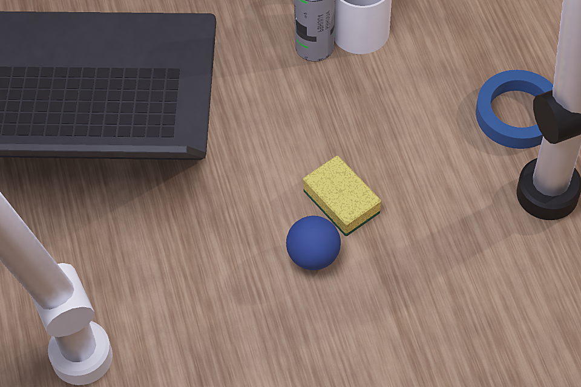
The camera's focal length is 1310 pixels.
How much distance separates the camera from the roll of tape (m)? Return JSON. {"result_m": 1.69}
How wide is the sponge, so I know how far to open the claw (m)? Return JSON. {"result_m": 0.06}
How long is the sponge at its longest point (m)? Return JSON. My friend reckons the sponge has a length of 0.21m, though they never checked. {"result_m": 0.09}
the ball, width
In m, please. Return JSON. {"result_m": 0.06}
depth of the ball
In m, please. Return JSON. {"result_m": 1.56}
